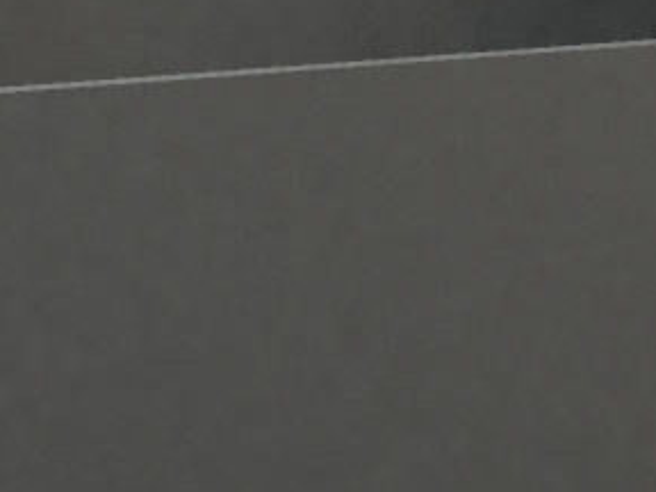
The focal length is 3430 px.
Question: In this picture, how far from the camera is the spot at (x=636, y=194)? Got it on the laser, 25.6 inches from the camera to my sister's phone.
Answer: 28.9 inches

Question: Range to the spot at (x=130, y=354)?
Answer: 27.4 inches

